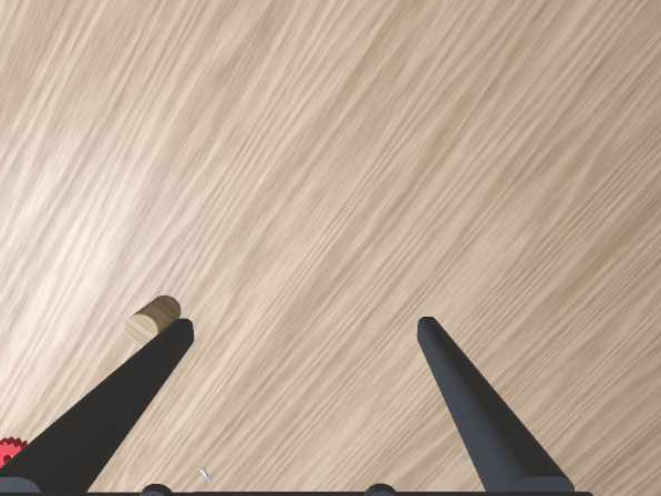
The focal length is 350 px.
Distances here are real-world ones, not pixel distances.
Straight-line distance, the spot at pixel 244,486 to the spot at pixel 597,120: 47.4 cm.
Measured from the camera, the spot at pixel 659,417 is 33.6 cm away.
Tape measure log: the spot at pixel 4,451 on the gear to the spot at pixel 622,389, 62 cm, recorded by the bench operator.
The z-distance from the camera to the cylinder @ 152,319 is 27.6 cm.
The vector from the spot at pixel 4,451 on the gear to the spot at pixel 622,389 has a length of 62 cm.
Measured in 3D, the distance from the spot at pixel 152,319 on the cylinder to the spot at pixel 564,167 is 35.7 cm.
